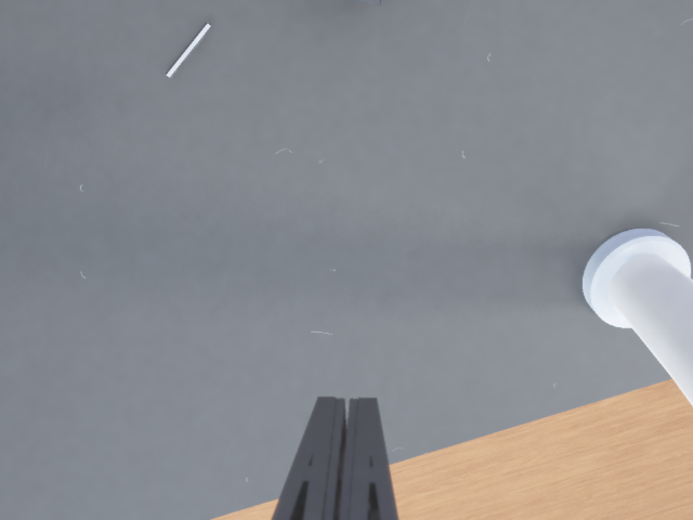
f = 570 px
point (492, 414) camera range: 0.552 meters
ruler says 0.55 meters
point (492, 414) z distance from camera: 0.55 meters
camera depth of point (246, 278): 0.476 meters
